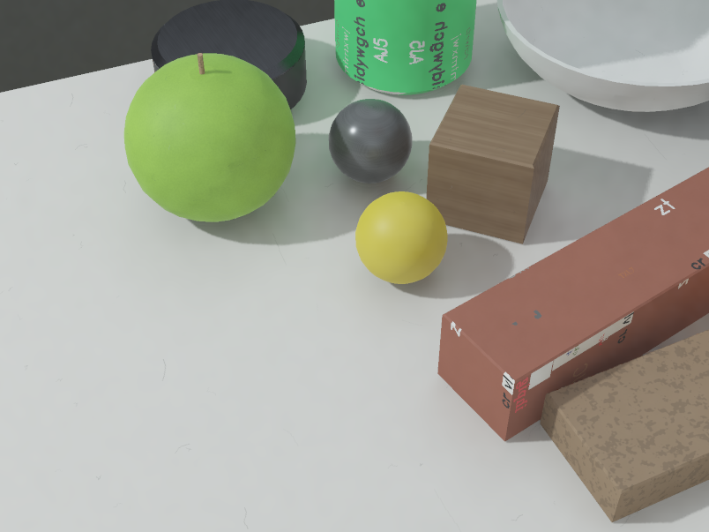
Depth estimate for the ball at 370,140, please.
roughly 53.2 cm
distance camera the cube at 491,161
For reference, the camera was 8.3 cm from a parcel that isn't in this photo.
roughly 50.1 cm
